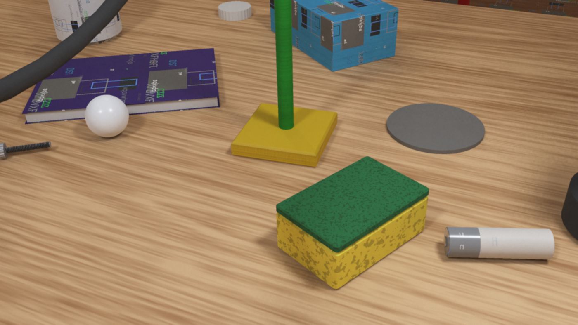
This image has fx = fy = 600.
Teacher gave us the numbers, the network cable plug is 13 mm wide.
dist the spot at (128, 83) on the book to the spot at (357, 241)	360 mm.
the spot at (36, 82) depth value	214 mm.
